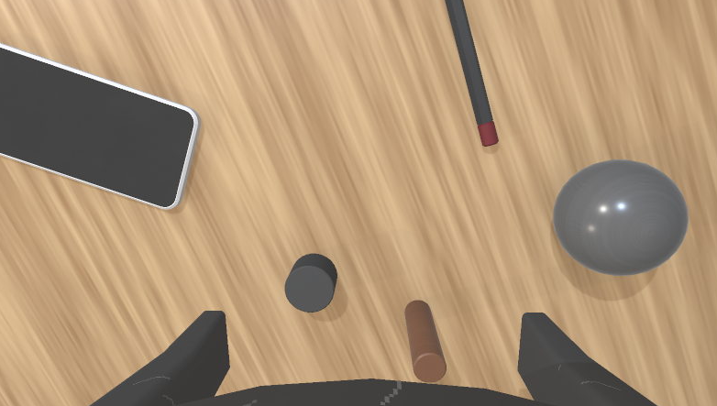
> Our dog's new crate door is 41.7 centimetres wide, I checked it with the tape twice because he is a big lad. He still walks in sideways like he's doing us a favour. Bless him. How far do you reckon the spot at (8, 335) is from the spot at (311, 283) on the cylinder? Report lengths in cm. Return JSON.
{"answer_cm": 23.6}
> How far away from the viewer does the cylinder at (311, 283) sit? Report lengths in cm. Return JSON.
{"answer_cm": 27.9}
